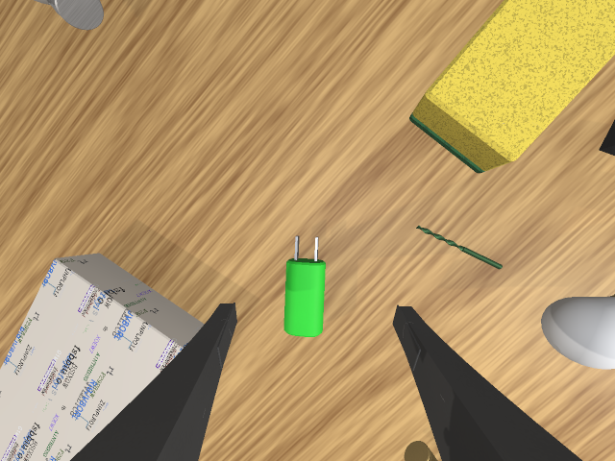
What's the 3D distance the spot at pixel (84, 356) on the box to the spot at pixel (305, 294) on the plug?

14.7 centimeters

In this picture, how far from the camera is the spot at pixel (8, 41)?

19.3 centimeters

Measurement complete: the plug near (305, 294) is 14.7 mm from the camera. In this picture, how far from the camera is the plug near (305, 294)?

It looks closer to 14.7 centimeters, so I'd double-check that 14.7 mm.

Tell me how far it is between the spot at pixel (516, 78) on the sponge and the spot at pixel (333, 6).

11.9 centimeters

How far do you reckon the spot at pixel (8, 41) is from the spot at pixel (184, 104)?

16.1 centimeters

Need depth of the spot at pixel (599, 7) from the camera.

11.3 centimeters

